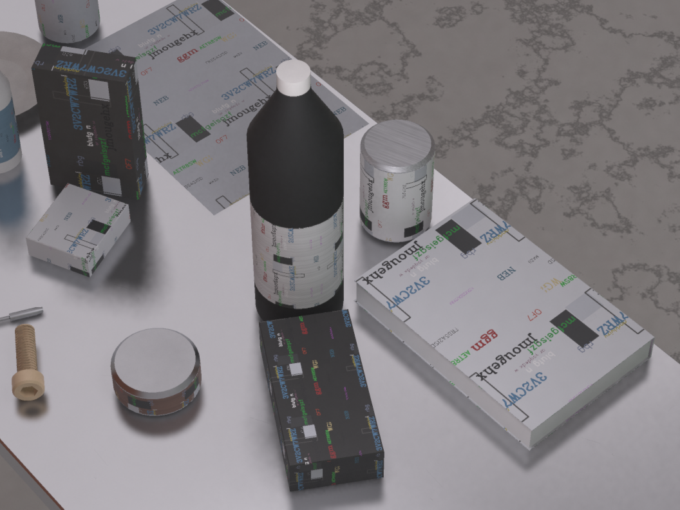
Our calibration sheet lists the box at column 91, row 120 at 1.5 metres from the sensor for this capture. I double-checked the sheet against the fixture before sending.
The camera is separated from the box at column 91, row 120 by 1.5 metres.
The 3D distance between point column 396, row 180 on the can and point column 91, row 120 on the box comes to 0.25 metres.
